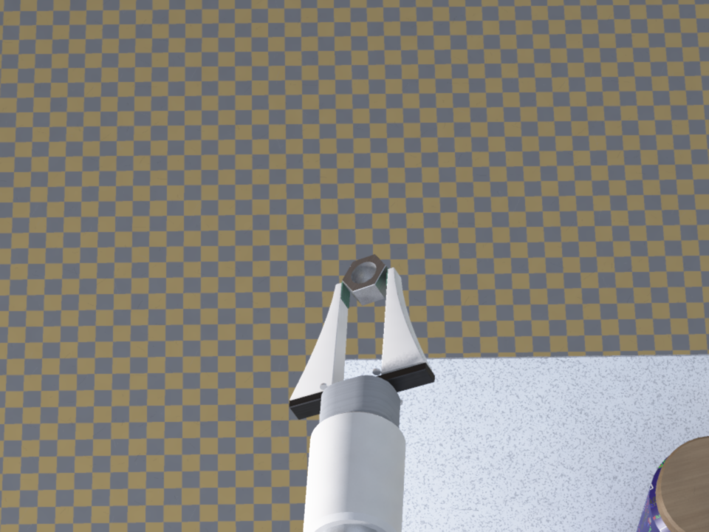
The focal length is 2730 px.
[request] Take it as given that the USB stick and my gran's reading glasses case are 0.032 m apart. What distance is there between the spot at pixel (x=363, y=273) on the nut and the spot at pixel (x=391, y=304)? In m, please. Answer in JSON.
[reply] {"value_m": 0.05}
